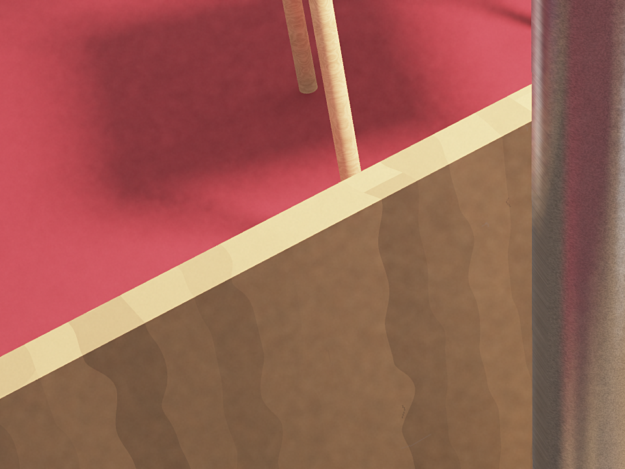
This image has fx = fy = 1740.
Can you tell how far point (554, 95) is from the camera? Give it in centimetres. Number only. 47.7
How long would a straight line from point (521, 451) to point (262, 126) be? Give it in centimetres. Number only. 179.8
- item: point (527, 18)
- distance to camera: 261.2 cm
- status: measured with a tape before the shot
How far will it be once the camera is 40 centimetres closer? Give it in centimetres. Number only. 221.2
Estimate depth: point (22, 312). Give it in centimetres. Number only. 225.8
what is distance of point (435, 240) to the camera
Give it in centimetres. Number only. 67.2
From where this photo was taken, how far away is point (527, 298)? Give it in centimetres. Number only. 71.9
